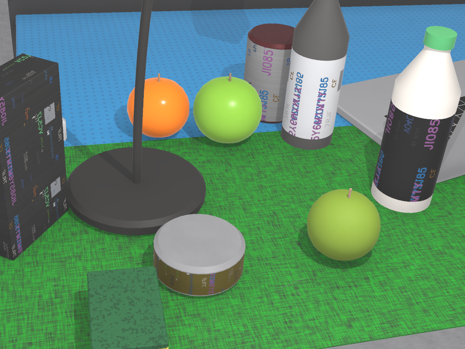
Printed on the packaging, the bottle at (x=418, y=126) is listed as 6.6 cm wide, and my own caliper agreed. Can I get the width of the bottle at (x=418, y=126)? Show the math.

Real size = 6.6 cm (from the question)
No estimate is needed, so the answer is 6.6 cm.
